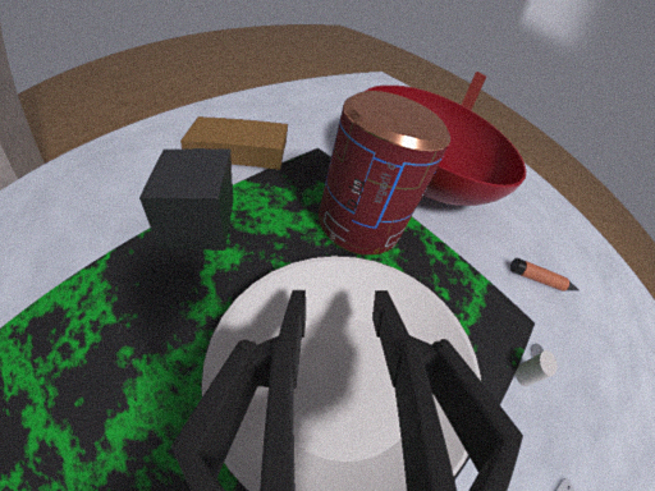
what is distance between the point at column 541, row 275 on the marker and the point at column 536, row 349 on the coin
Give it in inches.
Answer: ~3.2 in
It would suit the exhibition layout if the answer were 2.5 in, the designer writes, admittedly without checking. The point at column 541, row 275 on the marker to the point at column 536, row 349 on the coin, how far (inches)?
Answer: ~3.2 in
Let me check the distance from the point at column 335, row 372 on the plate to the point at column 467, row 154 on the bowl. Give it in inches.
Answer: ~12.7 in
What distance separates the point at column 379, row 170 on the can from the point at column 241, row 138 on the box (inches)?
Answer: ~6.4 in
